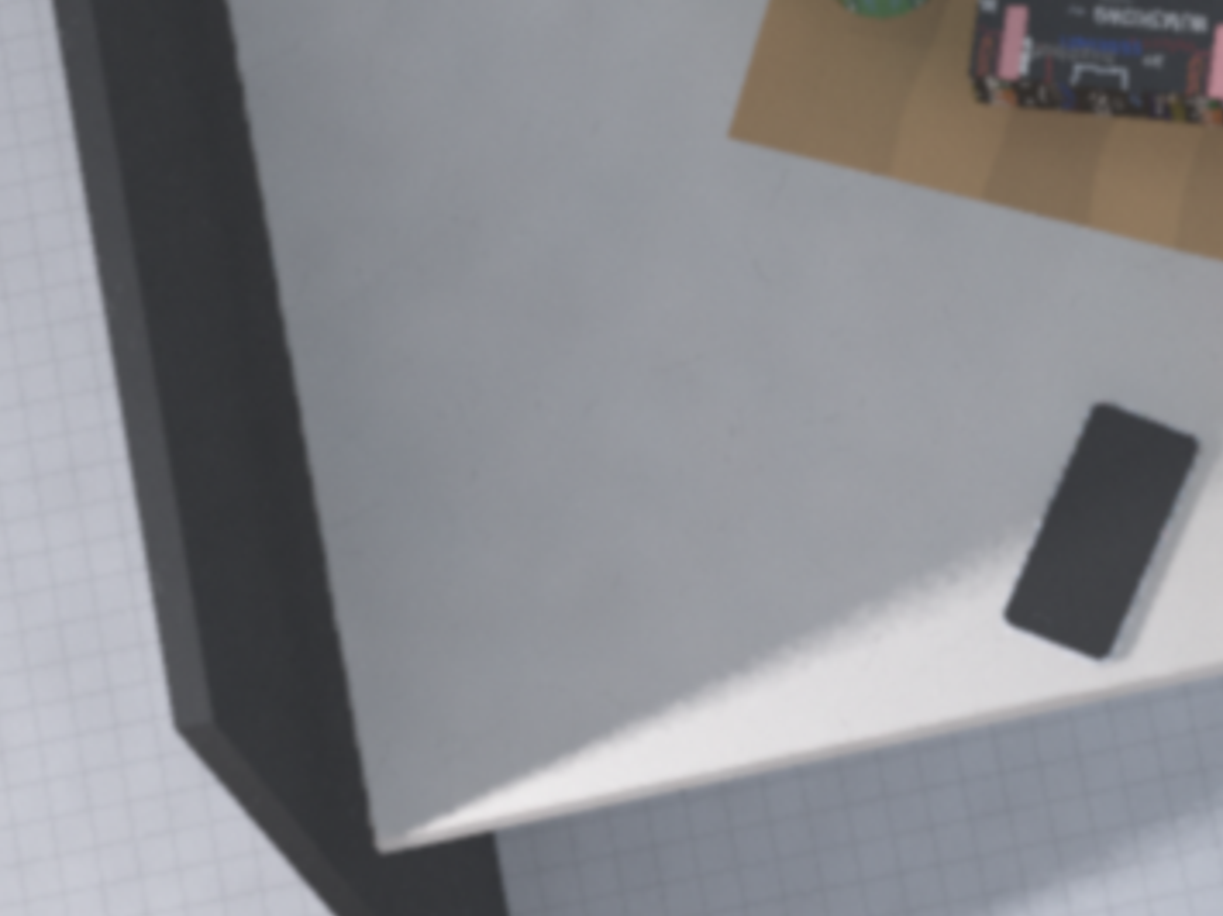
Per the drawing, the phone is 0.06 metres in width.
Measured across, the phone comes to 0.06 metres.
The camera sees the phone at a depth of 3.39 metres.
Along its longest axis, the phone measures 0.12 metres.
